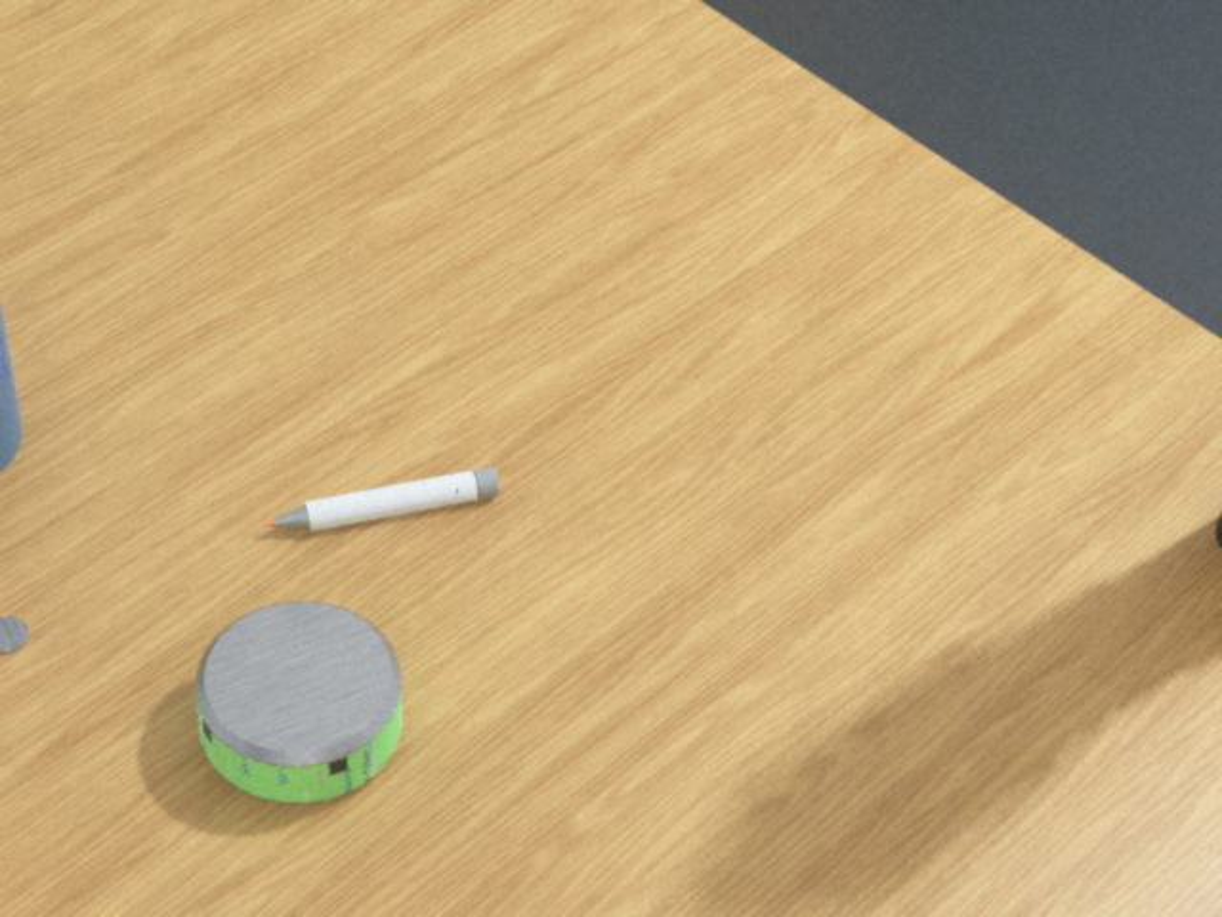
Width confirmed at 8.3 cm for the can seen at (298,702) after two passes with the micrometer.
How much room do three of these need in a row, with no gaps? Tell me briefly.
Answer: That comes to 24.9 cm.
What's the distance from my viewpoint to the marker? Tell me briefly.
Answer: The z-distance from the camera to the marker is 112.6 cm.
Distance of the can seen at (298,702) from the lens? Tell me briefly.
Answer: Along the camera's viewing axis, the can seen at (298,702) is 102.1 cm out.
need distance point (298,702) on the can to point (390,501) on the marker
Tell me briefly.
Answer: Going straight from point (298,702) on the can to point (390,501) on the marker covers 13.6 cm.
